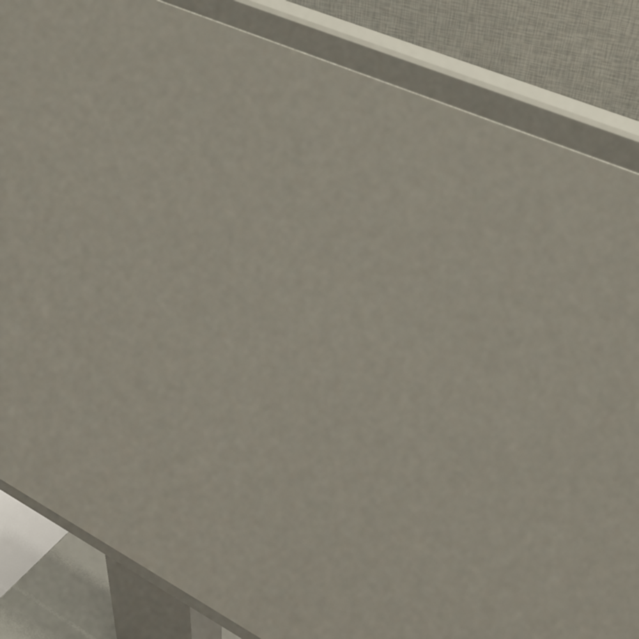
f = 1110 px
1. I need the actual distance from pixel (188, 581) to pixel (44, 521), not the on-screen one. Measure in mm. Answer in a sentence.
It comes to 230 millimeters.
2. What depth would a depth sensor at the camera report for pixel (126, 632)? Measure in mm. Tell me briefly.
Close to 610 millimeters.
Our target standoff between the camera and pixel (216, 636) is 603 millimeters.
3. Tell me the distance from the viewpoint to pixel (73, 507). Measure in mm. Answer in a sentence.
That's 535 millimeters.
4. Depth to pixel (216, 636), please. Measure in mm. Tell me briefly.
597 millimeters, roughly.
